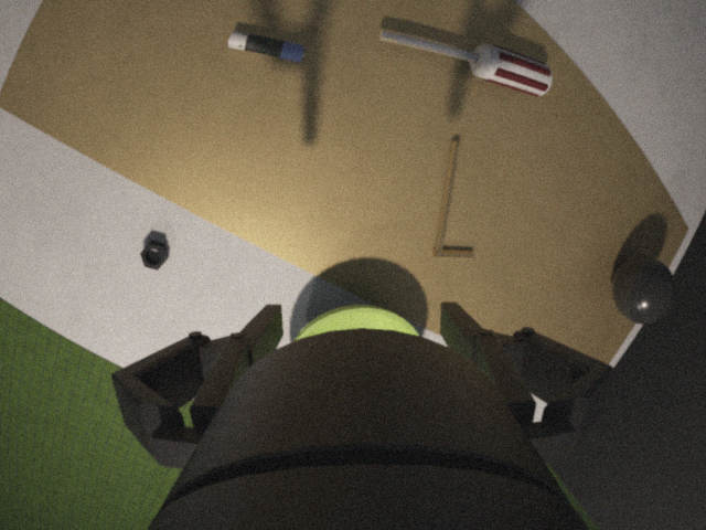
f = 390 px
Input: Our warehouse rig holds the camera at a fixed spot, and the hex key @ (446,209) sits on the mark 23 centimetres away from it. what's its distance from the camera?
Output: The z-distance from the camera to the hex key @ (446,209) is 23 centimetres.
